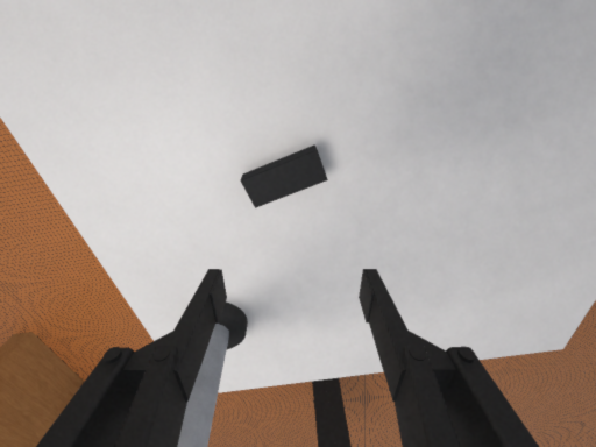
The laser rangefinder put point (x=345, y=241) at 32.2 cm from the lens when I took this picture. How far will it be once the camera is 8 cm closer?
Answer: 24.2 cm
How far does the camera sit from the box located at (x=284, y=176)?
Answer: 25.3 cm
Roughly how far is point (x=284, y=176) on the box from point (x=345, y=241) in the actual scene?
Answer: 12.2 cm
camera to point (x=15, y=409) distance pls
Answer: 138.3 cm
